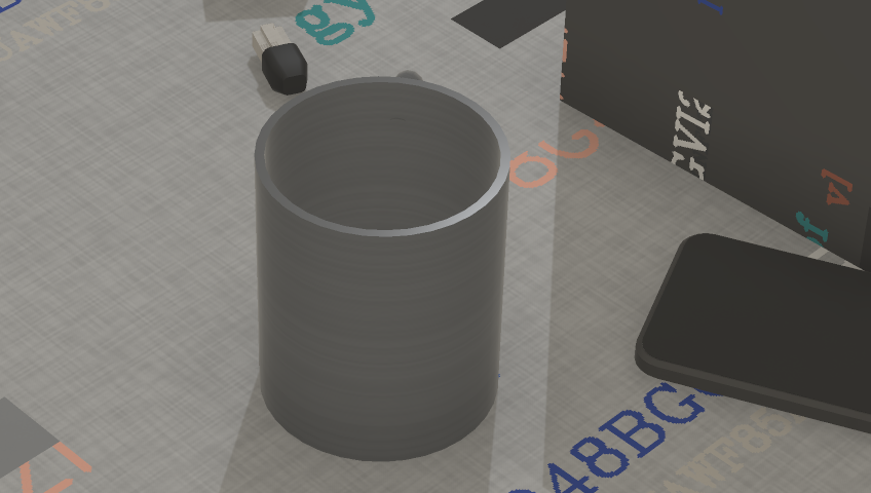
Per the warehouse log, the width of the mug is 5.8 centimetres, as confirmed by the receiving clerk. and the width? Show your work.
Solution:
Real size = 5.8 cm (given)
No estimate is needed, so the answer is 5.8 cm.
